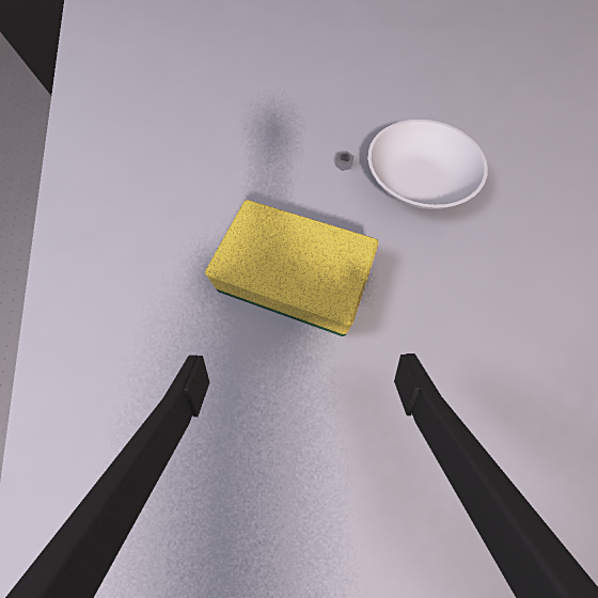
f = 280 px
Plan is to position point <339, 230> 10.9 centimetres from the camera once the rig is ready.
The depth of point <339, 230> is 21.8 centimetres.
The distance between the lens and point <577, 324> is 22.4 centimetres.
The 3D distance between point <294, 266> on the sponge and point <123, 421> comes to 16.5 centimetres.
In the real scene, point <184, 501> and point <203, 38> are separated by 51.3 centimetres, point to point.
